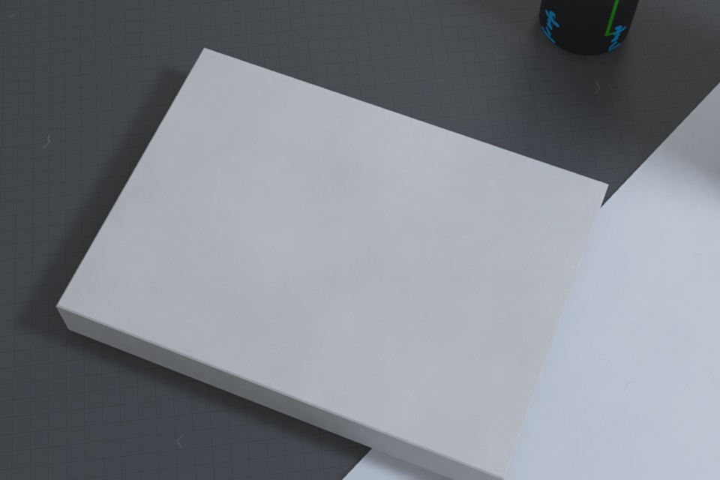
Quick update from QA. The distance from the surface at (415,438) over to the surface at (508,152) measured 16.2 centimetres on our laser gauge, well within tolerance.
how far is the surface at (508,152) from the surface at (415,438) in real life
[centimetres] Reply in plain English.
Straight-line distance, the surface at (415,438) to the surface at (508,152): 16.2 centimeters.
